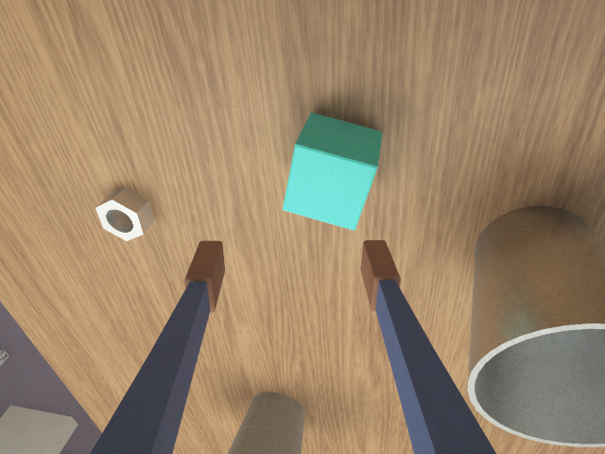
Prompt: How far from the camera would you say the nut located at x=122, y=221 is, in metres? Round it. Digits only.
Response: 0.3

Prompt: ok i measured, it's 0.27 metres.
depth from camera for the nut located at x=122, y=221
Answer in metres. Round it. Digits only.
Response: 0.27

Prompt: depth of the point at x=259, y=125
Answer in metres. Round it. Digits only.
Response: 0.21

